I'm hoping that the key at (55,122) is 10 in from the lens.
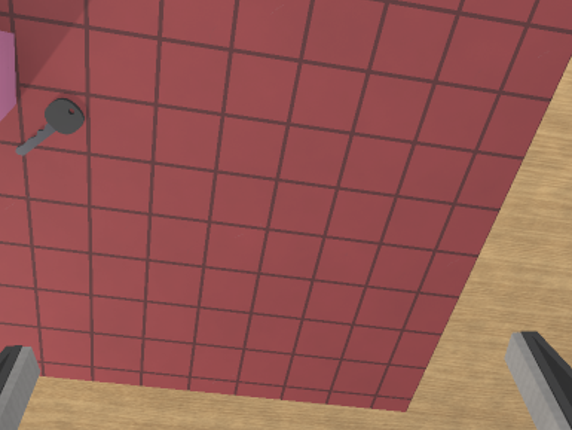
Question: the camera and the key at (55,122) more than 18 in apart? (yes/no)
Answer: no

